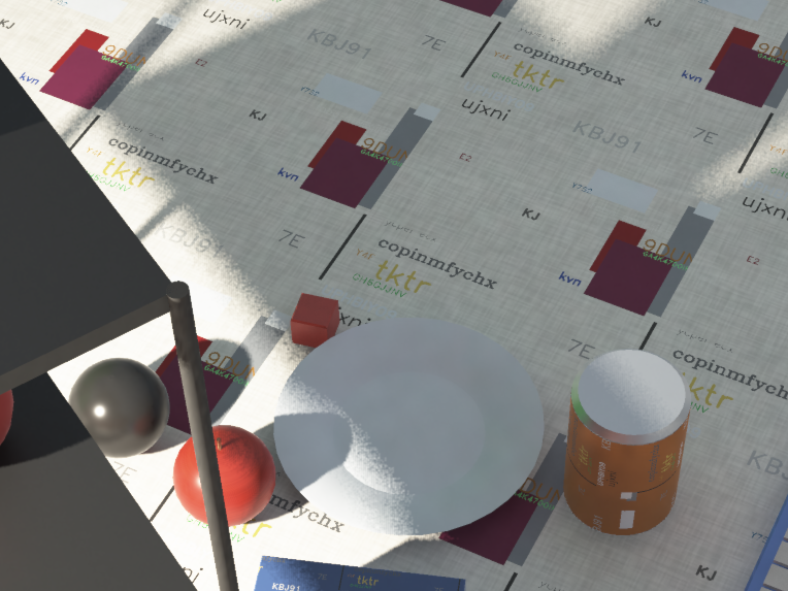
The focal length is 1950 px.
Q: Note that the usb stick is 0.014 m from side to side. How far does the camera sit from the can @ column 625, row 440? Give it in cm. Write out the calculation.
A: Real size ≈ 7.2 cm
Edge pixels: (567, 437), (683, 447)
Size in the image = √((683 - 567)² + (447 - 437)²) = 116 px
Depth = focal length × real size / size in the image = 1950 × 7.2 / 116 = 121.0 cm
